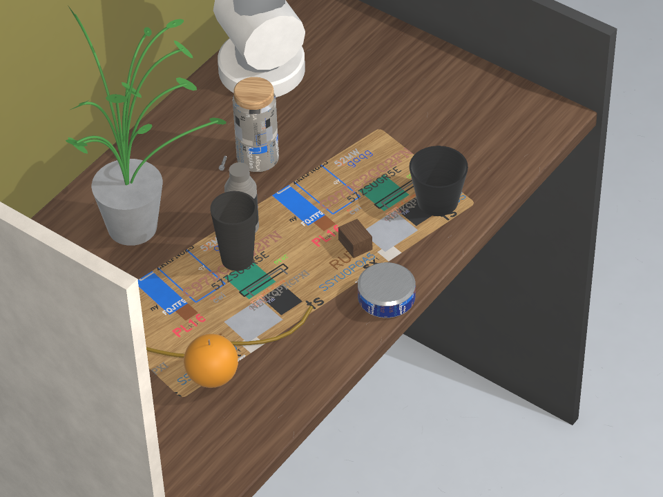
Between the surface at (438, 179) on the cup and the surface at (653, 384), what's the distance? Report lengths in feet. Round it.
3ft.
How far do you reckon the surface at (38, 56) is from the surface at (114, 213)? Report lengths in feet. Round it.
1ft.
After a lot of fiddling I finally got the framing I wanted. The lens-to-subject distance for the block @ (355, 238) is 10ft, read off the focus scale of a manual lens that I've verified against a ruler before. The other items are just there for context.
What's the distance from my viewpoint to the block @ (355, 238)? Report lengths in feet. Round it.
10ft.
